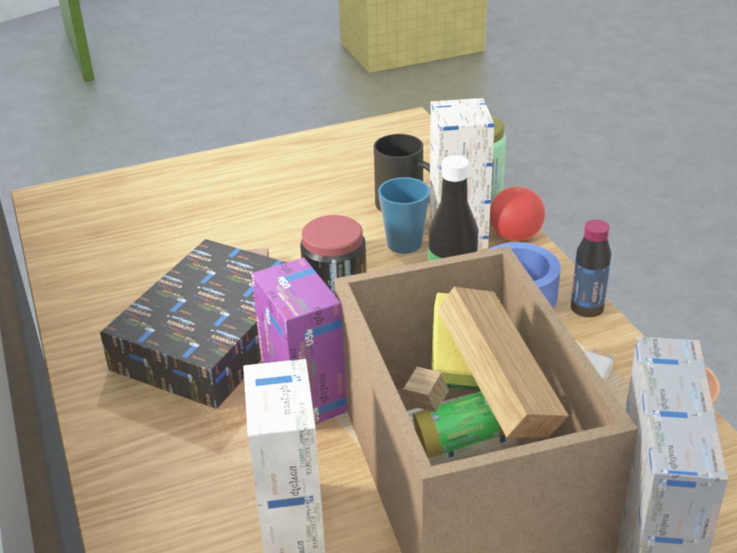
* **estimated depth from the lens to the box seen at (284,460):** 929 mm
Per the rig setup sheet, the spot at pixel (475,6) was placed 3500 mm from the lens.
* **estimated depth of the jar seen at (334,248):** 1279 mm
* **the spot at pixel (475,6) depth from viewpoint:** 3500 mm
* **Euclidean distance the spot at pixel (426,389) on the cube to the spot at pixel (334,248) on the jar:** 340 mm
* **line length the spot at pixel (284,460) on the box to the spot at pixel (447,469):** 154 mm
